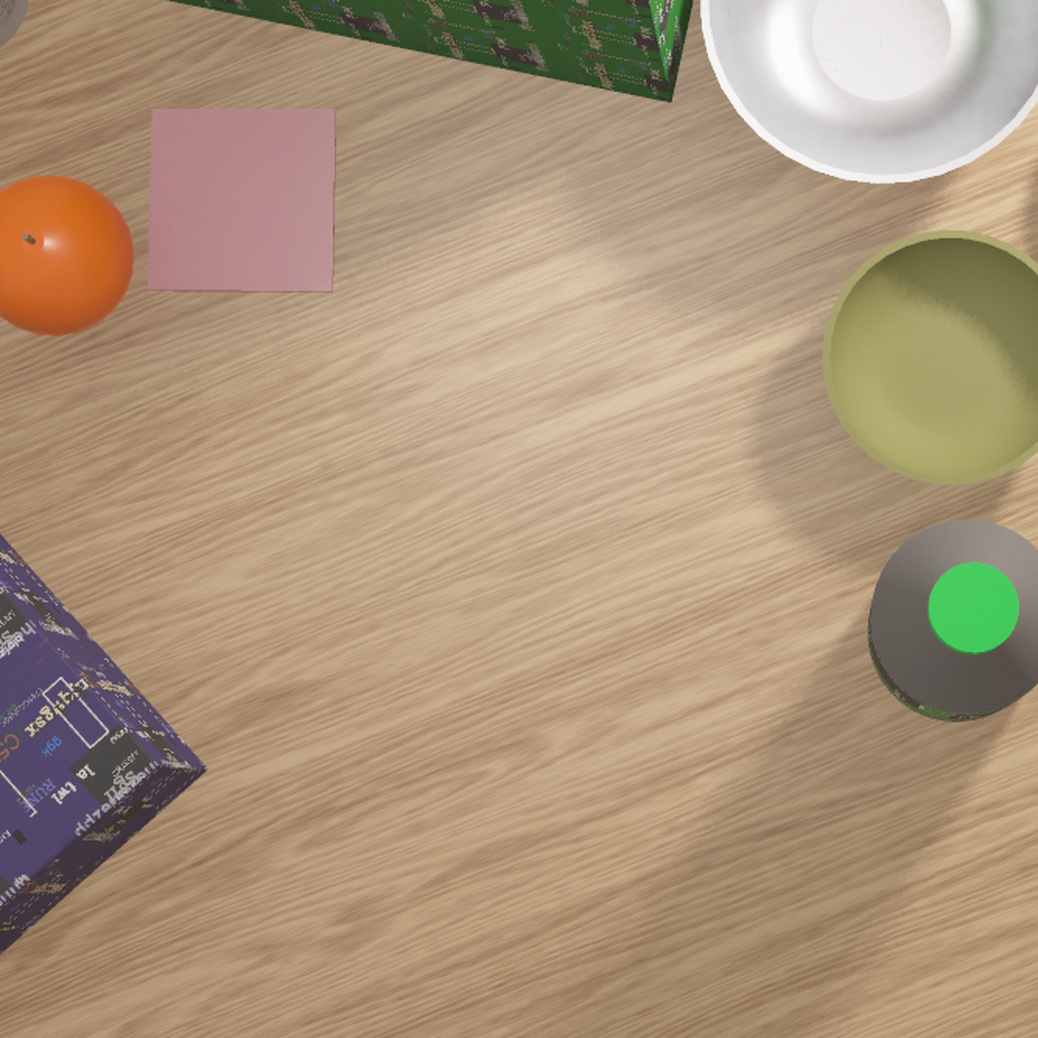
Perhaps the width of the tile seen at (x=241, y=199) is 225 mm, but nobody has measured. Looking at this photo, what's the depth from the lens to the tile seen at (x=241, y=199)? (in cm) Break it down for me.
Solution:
Physical size: about 7.0 cm
Opposite edges: (150, 199), (334, 200)
Size in the image = sqrt((334 - 150)^2 + (200 - 199)^2) = 184 px
Focal length: about 2950 px
Distance = focal length * physical size / size in the image = 2950 * 7.0 / 184 = 112.2 cm
